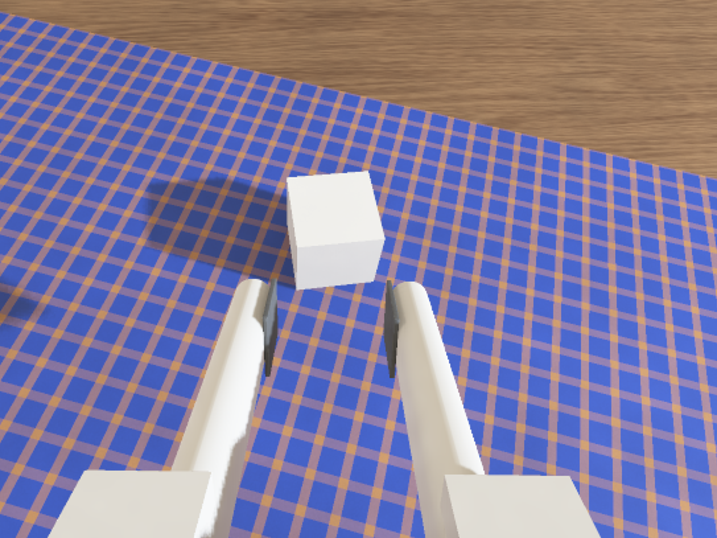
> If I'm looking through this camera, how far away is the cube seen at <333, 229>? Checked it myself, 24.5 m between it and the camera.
It looks closer to 24.5 cm, so I'd double-check that 24.5 m.
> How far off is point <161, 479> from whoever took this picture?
approx. 8.9 cm
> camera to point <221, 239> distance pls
approx. 28.4 cm
